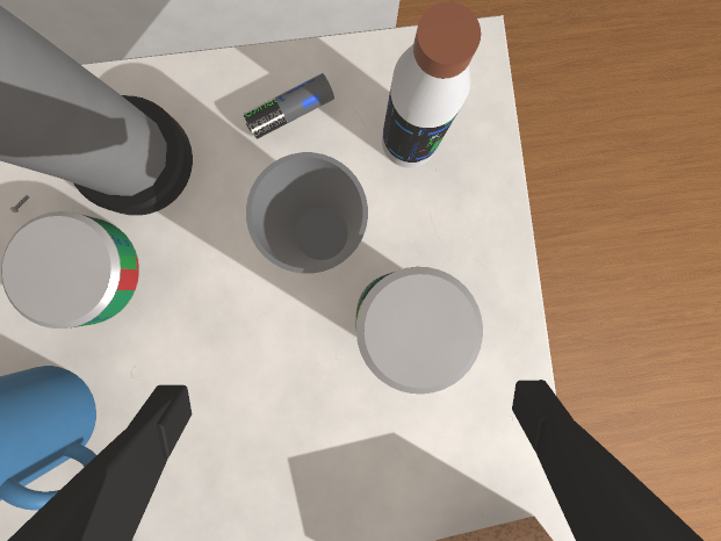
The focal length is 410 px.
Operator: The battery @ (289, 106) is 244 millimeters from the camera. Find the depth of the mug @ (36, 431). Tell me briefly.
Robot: 206 millimeters.
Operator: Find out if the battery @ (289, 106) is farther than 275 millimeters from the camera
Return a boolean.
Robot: False
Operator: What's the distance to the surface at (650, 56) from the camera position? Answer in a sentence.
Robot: The depth is 842 millimeters.
